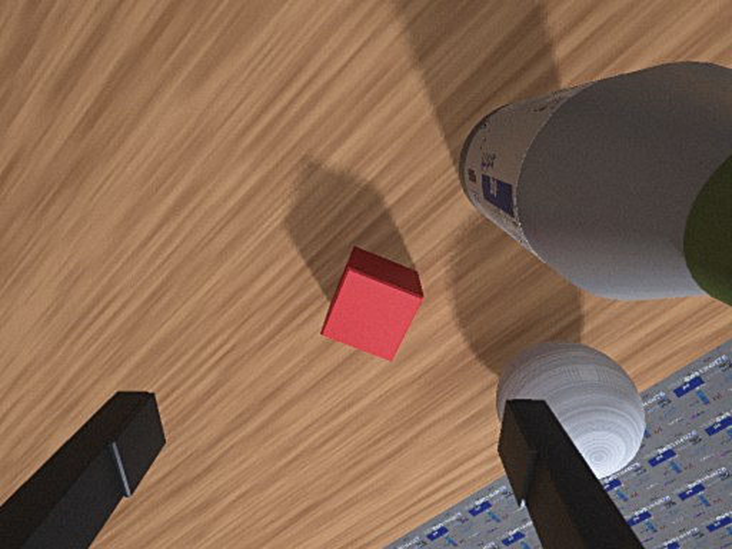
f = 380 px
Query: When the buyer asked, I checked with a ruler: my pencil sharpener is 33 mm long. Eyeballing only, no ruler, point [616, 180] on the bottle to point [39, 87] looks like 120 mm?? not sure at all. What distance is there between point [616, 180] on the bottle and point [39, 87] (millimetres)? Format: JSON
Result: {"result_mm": 239}
